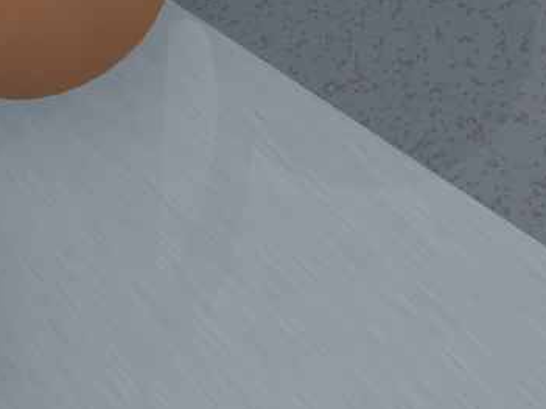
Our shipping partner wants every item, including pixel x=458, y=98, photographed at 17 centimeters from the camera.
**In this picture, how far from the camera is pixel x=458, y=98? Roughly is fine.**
Pixel x=458, y=98 sits 20 centimeters from the camera.

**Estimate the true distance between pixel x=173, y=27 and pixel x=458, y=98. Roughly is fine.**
As the crow flies, pixel x=173, y=27 to pixel x=458, y=98 is 9 centimeters.

